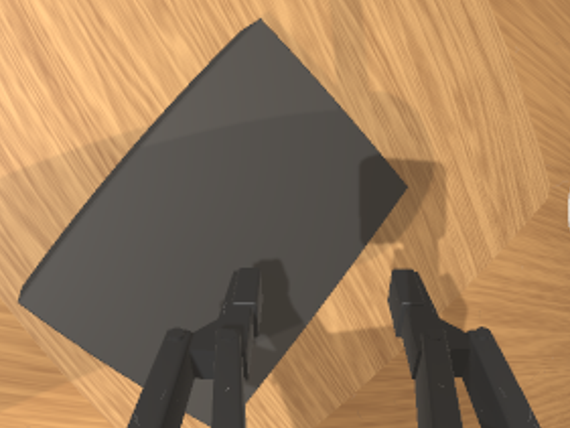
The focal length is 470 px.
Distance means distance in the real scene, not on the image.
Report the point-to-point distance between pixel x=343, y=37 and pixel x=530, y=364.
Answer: 291 millimetres
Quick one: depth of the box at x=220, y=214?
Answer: 181 millimetres
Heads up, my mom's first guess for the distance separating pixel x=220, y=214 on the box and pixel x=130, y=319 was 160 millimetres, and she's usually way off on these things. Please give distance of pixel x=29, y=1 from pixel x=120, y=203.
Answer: 93 millimetres
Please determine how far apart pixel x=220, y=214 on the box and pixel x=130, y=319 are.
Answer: 53 millimetres
